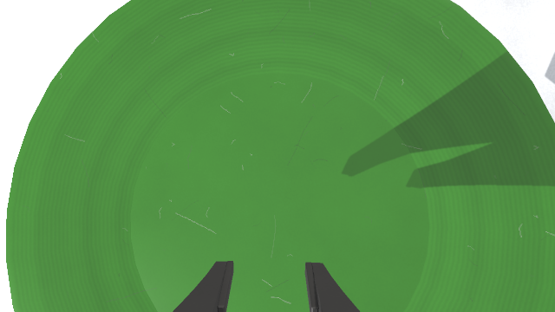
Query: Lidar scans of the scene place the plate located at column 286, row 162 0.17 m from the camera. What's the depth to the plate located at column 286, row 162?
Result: Based on your figure, 0.17 m.
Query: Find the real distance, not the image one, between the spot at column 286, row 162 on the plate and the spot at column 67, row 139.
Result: It comes to 0.113 m.
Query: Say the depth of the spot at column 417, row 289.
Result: 0.159 m.
